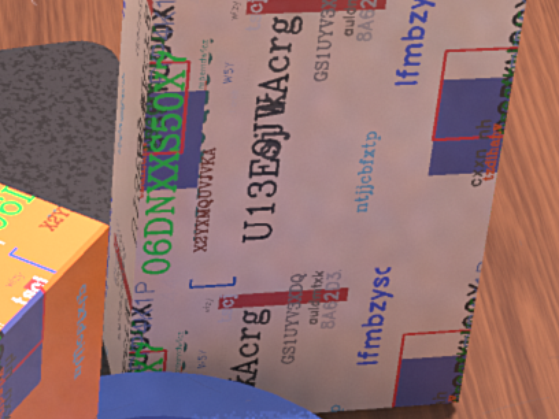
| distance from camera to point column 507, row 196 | 79.6 cm |
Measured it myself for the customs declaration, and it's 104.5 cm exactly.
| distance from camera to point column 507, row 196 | 104.5 cm |
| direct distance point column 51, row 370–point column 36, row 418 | 1.3 cm |
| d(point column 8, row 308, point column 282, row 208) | 24.6 cm |
